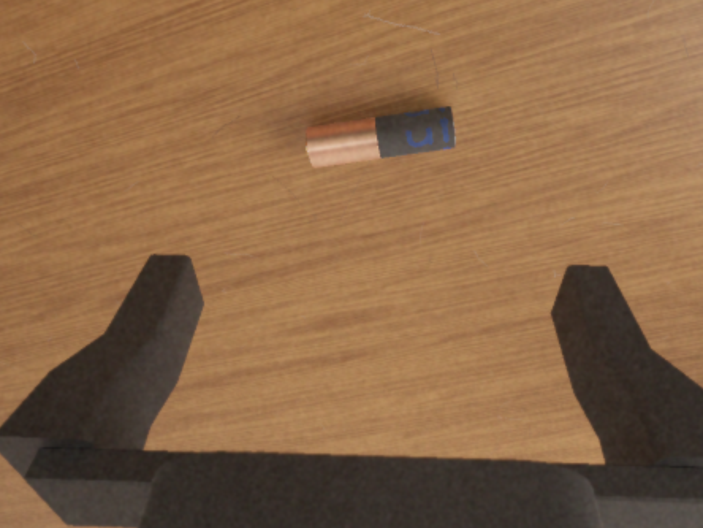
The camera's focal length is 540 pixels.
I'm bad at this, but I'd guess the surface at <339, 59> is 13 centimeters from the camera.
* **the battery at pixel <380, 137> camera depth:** 18 centimeters
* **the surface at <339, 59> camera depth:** 17 centimeters
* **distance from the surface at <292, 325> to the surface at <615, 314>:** 18 centimeters
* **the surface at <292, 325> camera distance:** 27 centimeters
